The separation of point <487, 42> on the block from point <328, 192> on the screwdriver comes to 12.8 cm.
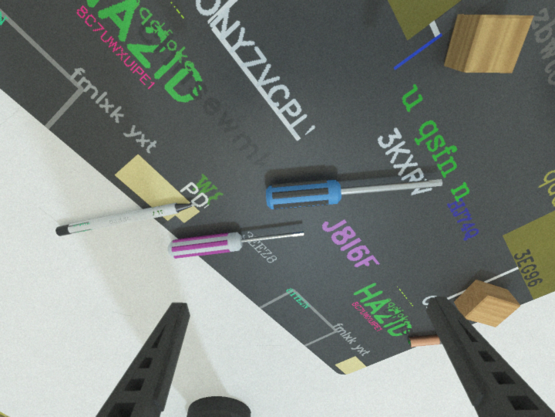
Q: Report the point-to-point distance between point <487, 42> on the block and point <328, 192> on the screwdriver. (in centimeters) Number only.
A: 12.8
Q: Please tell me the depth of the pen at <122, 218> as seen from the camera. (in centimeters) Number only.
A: 26.1
